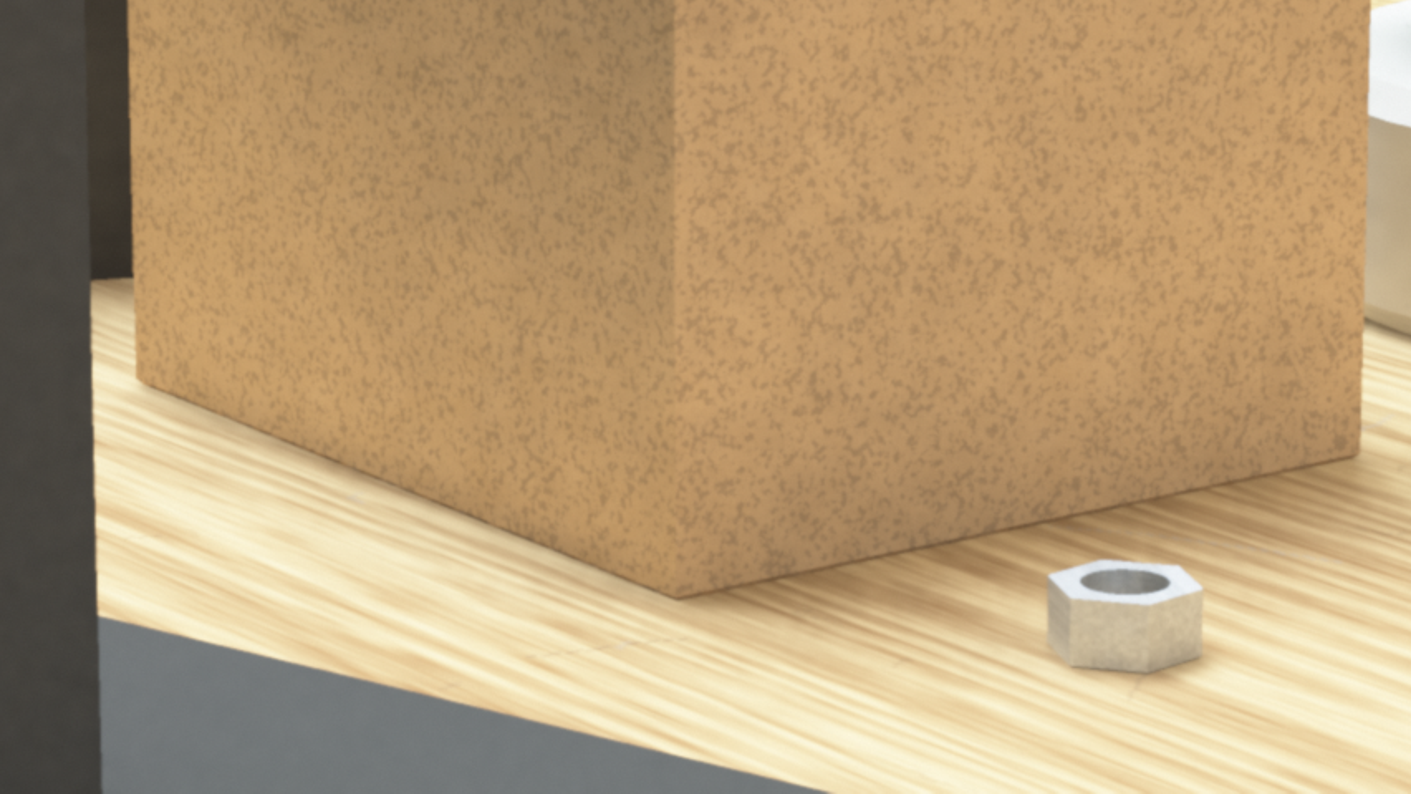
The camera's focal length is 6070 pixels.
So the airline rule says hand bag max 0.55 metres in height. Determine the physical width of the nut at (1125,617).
0.018 metres
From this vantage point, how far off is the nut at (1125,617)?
0.7 metres
